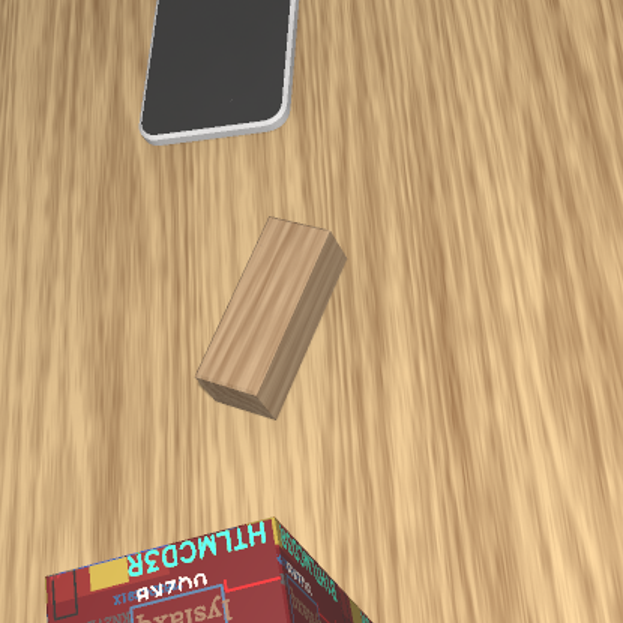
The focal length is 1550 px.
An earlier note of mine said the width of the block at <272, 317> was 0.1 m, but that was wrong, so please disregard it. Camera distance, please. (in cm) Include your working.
True size ≈ 3.8 cm
Endpoints: (232, 298), (313, 333)
Size in the image = √((313 − 232)² + (333 − 298)²) = 88 px
Distance = focal length × true size / size in the image = 1550 × 3.8 / 88 = 66.9 cm
